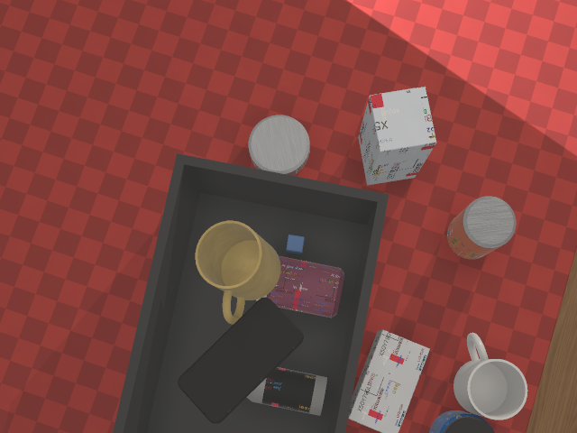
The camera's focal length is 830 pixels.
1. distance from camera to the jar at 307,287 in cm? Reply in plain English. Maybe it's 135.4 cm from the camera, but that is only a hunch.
Somewhere near 107.1 cm.
